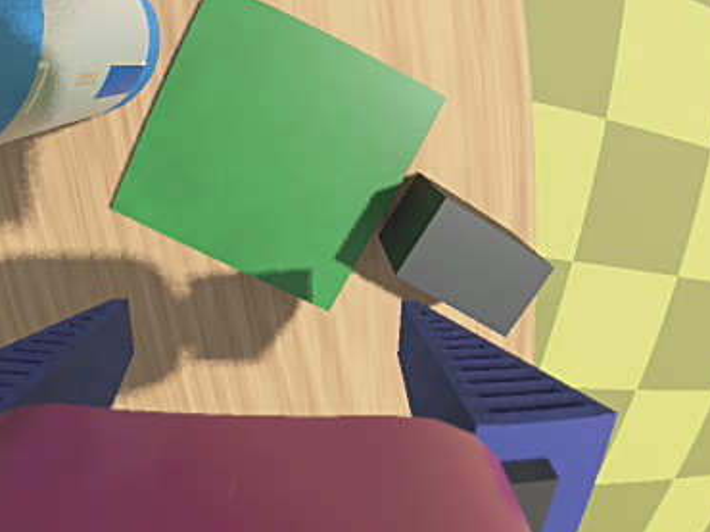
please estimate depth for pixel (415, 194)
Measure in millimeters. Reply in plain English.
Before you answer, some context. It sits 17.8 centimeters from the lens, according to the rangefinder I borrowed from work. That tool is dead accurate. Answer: It's 178 millimeters away.
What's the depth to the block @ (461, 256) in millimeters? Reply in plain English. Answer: 158 millimeters.
